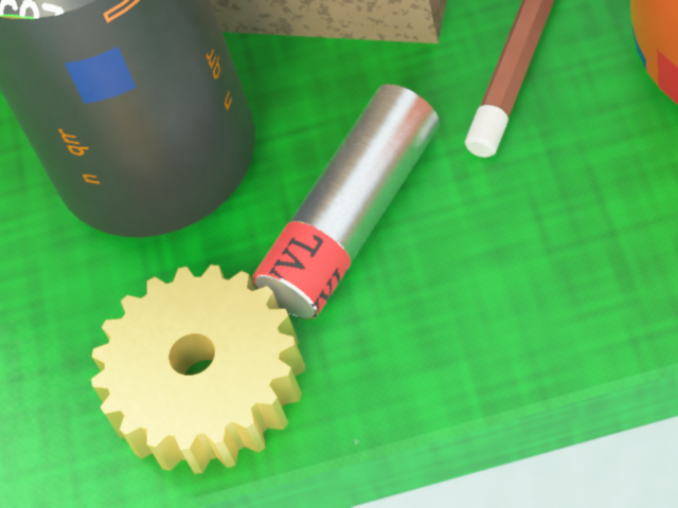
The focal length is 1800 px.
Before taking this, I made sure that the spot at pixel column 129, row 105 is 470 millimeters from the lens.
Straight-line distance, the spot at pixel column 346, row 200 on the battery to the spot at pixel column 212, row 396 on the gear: 67 millimeters.
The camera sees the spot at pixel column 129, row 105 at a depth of 470 millimeters.
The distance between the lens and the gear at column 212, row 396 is 480 millimeters.
